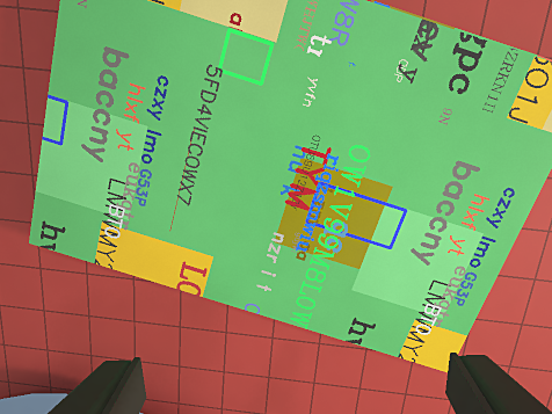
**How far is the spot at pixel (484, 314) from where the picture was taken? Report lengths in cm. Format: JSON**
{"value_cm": 21.1}

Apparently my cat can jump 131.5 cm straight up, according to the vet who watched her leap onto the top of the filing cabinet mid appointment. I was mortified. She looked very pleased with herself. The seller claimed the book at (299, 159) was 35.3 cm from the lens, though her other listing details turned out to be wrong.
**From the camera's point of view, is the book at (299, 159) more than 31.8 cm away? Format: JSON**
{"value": false}

